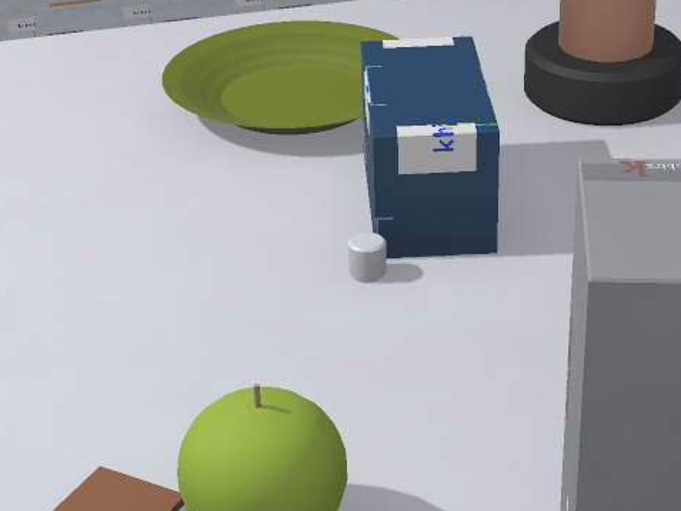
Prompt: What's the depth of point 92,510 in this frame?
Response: 67.3 cm

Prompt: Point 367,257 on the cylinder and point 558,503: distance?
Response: 20 cm

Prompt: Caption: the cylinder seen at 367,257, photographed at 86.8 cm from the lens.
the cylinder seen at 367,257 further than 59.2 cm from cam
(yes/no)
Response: yes

